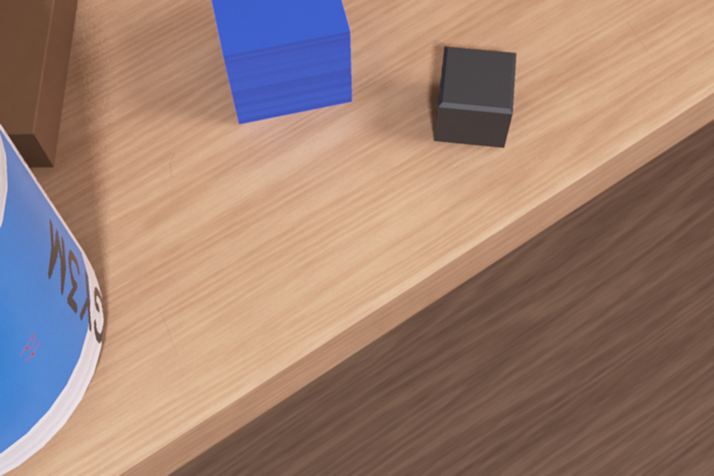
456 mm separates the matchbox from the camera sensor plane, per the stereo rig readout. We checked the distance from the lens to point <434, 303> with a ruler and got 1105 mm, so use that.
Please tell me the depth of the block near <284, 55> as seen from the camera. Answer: 243 mm
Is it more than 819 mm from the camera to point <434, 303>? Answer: Yes
